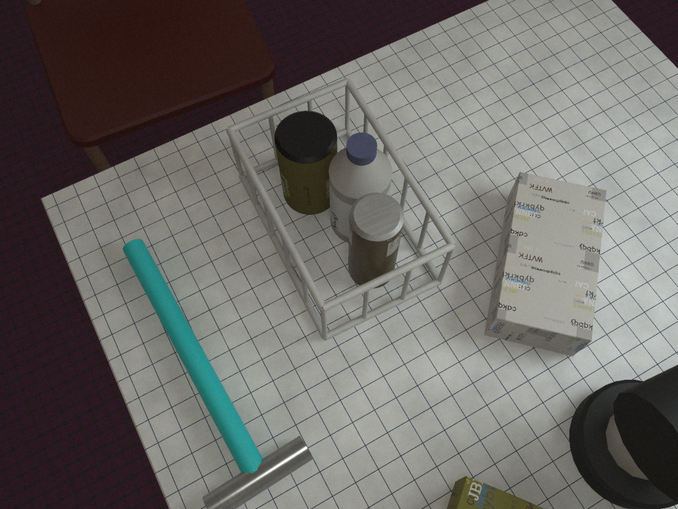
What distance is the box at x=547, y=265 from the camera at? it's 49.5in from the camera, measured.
You said it's 49.5in.

